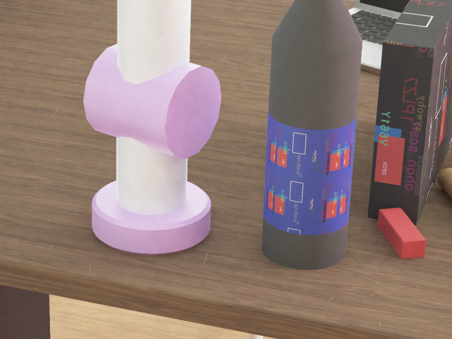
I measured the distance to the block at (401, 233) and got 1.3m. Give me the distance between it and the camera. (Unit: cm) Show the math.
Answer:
Distance = 130.0 cm (from the question)
So the depth is 130.0 cm.
